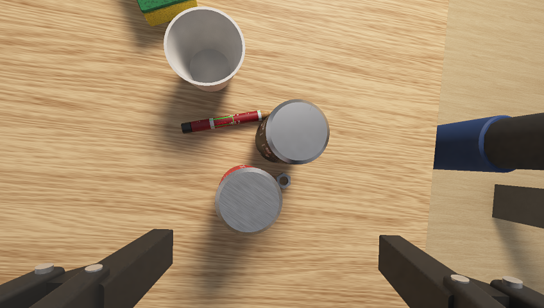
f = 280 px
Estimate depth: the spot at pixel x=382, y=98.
In camera coordinates, the spot at pixel x=382, y=98 has a depth of 42.1 cm.

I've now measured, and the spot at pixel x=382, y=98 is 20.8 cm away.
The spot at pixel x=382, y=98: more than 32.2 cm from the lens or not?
Nope.

